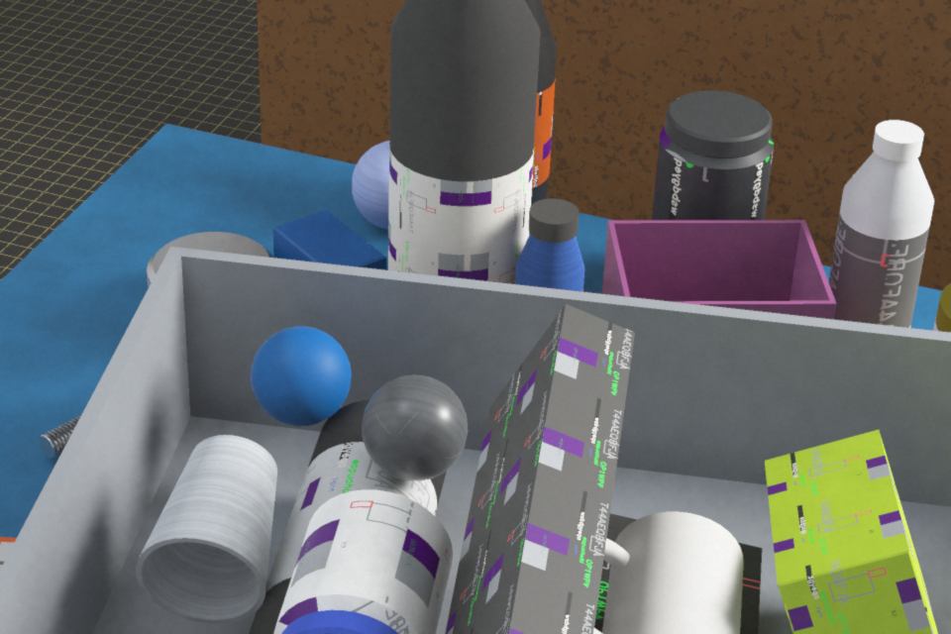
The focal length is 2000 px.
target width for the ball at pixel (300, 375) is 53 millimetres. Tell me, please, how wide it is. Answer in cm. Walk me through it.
Distance: about 111.8 cm
Endpoints: (265, 411), (336, 340)
Size in pixels = sqrt((336 - 265)^2 + (411 - 340)^2) = 100 px
Physical size = distance * size in pixels / focal length = 111.8 * 100 / 2000 = 5.6 cm
